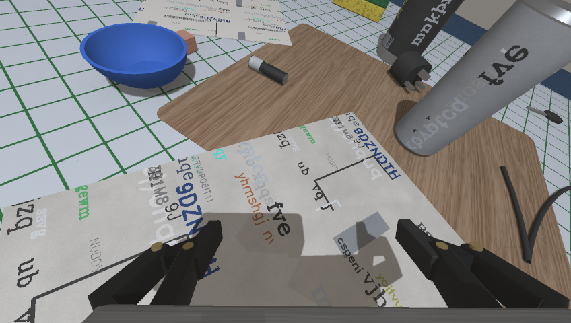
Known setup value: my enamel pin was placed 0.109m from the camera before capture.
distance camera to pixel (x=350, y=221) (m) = 0.162
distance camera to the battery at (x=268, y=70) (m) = 0.232
